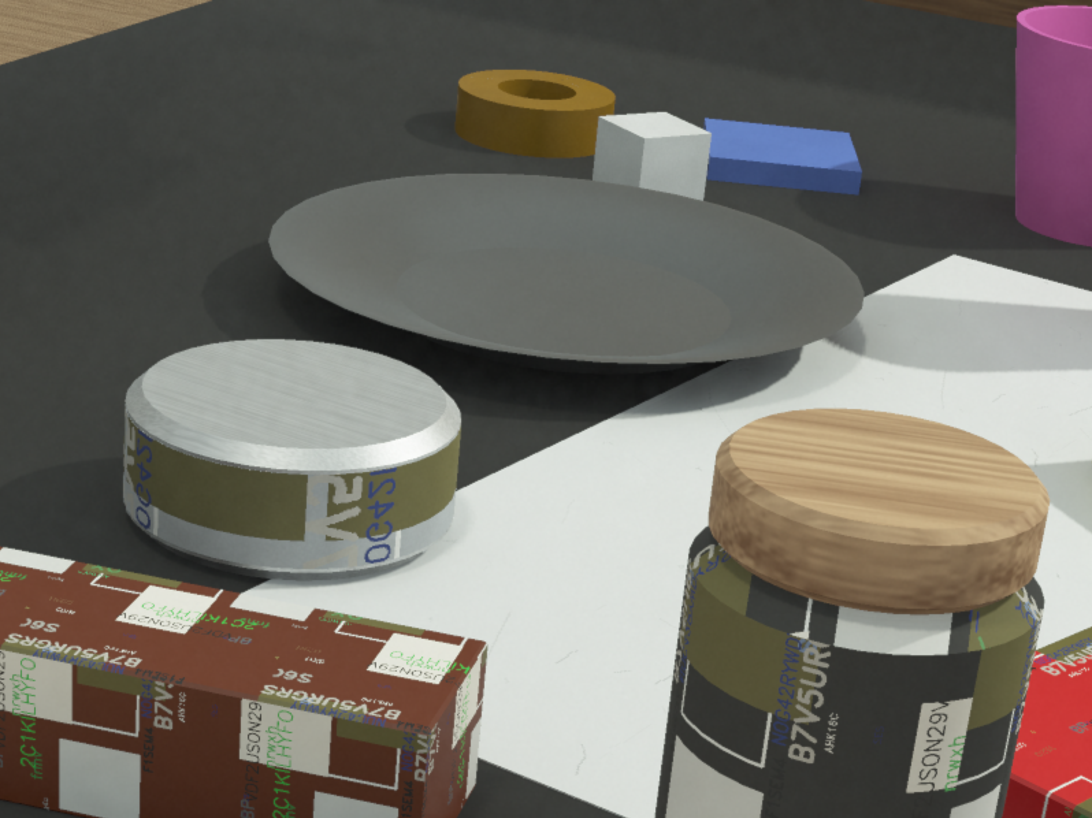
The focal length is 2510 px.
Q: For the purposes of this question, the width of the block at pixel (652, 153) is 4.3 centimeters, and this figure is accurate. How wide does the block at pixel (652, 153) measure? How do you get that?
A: Real span: about 4.3 cm, as given
So the width is 4.3 cm.
